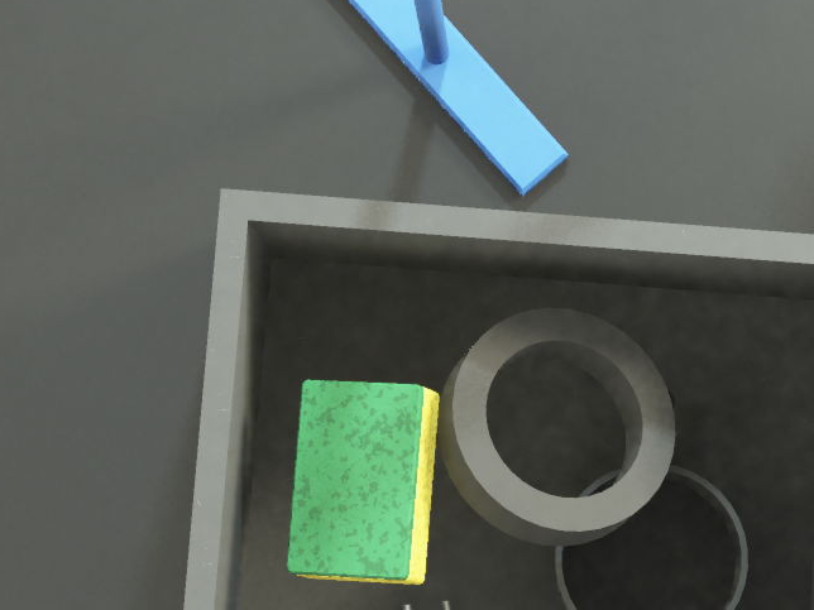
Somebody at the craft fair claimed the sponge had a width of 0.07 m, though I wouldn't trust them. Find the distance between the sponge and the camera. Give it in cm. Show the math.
True span ≈ 6.2 cm
Edges: (295, 475), (431, 487)
Span in pixels = √((431 - 295)² + (487 - 475)²) = 137 px
Focal length ≈ 4390 px
Distance from the camera = focal length · true span / span in pixels = 4390 · 6.2 / 137 = 198.7 cm
